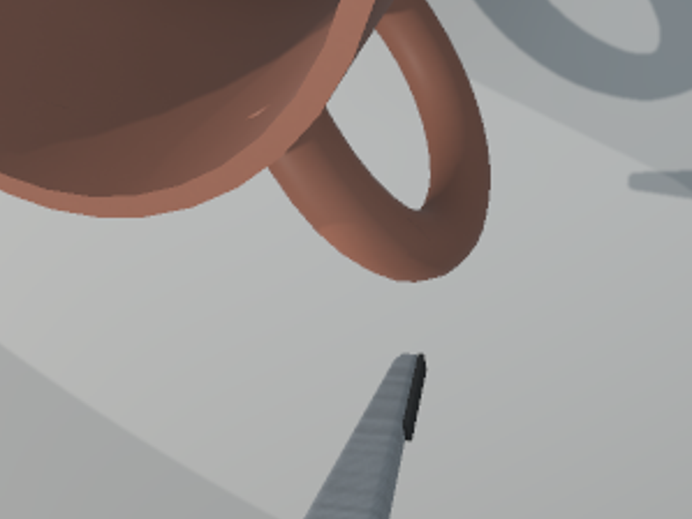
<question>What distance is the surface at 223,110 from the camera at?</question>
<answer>The surface at 223,110 sits about 0.106 meters away.</answer>
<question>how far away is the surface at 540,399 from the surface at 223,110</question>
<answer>Just about 0.14 meters.</answer>
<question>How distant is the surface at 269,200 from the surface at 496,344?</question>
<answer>It's about 0.067 meters.</answer>
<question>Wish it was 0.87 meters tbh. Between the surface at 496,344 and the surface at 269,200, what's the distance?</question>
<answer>The distance is about 0.067 meters.</answer>
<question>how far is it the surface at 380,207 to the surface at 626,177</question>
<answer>I get 0.084 meters.</answer>
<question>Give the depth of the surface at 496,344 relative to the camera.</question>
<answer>I'd estimate 0.205 meters.</answer>
